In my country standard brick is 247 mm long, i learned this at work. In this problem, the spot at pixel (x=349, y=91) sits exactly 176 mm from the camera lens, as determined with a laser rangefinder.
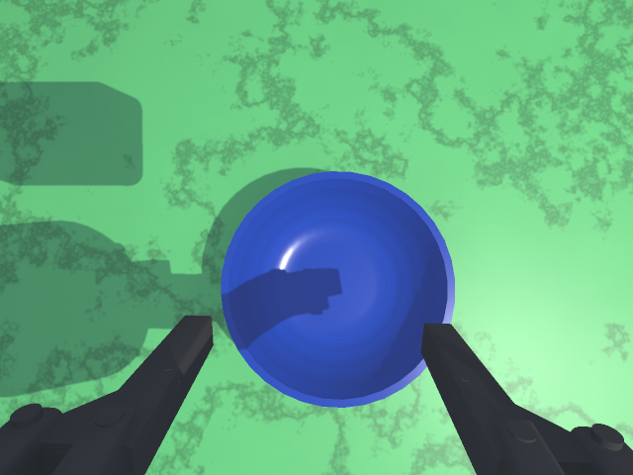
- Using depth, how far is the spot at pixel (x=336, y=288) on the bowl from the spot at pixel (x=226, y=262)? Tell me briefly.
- 51 mm
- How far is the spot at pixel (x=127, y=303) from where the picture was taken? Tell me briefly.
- 169 mm from the camera.
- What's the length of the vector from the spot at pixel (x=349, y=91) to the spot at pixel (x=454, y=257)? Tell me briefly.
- Straight line: 95 mm.
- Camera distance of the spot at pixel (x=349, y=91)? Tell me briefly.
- 176 mm from the camera.
